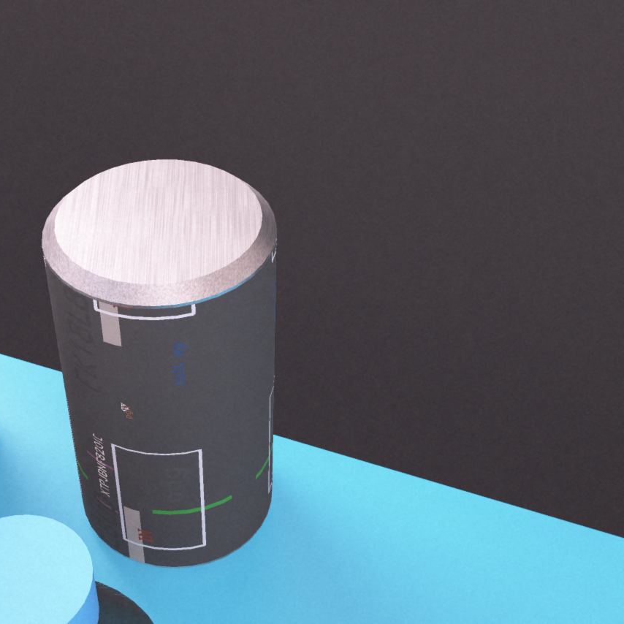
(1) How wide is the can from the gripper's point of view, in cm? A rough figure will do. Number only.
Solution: 6
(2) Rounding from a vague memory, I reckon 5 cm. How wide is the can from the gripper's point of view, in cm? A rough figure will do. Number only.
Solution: 6
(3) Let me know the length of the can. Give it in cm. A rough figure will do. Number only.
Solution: 13
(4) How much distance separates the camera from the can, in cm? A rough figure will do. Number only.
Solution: 30
